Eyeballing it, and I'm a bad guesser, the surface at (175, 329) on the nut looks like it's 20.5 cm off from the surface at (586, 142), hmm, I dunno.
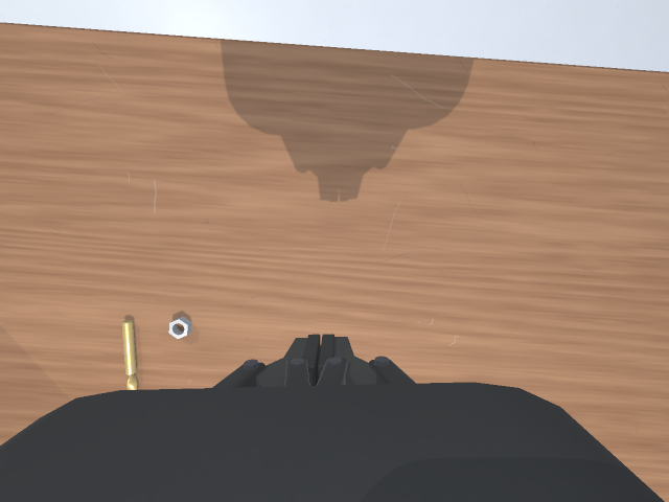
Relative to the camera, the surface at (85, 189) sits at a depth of 23.2 cm.
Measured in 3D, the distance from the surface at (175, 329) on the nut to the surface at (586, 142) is 31.4 cm.
